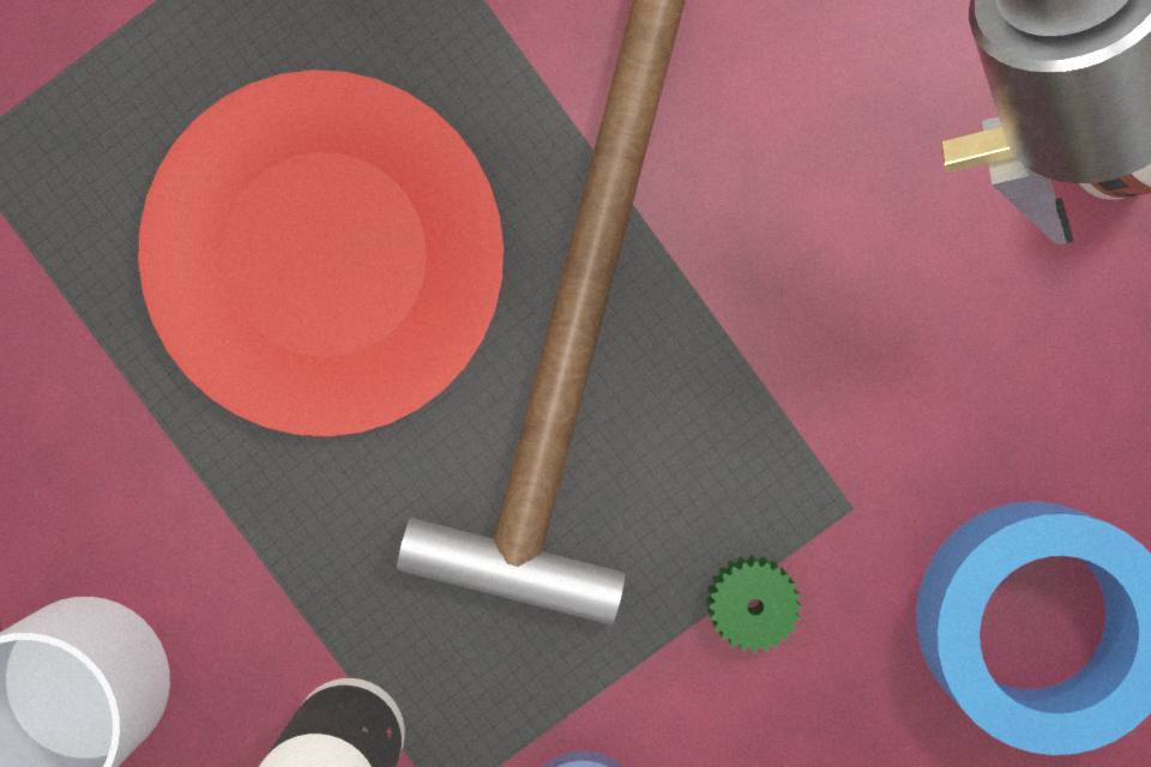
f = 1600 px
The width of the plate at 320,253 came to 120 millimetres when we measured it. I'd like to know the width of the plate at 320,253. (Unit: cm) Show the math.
Actual size = 12.0 cm (as stated)
So the width is 12.0 cm.
